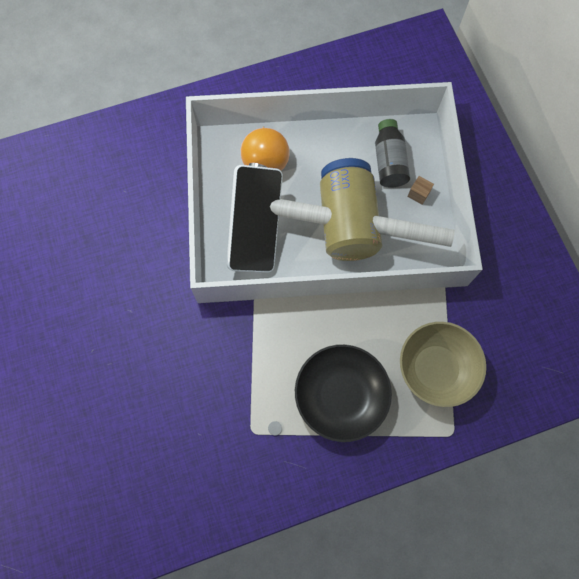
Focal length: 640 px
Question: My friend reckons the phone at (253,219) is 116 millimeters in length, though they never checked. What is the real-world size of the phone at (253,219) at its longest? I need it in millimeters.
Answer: roughly 148 millimeters

